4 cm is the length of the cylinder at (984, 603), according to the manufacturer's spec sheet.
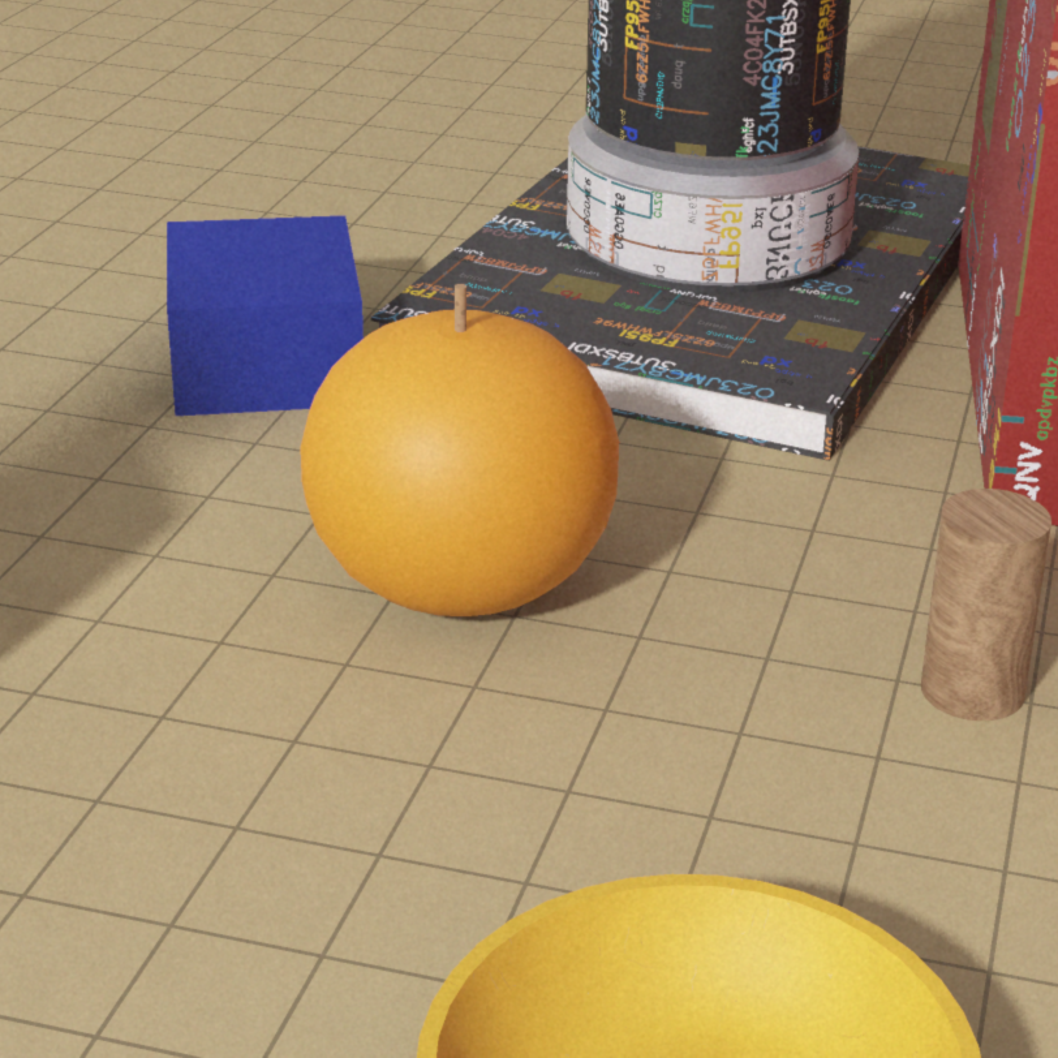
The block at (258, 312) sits 44.3 cm from the camera.
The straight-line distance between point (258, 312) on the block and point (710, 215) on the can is 10.5 cm.
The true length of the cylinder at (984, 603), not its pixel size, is 4 cm.
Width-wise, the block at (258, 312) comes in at 4 cm.
